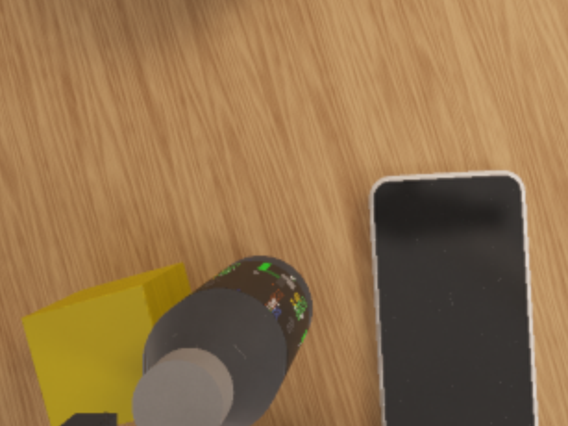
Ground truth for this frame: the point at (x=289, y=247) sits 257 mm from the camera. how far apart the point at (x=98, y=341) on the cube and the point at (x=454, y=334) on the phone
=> 119 mm.
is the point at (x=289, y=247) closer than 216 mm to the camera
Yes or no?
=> No.
